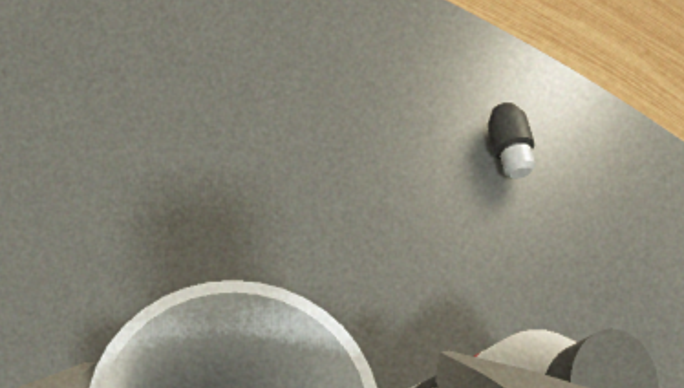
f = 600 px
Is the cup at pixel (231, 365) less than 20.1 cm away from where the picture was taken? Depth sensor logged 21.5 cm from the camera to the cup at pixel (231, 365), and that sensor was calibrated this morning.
Nope

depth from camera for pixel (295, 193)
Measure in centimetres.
30.8 cm

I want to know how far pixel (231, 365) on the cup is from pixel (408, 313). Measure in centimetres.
10.7 cm

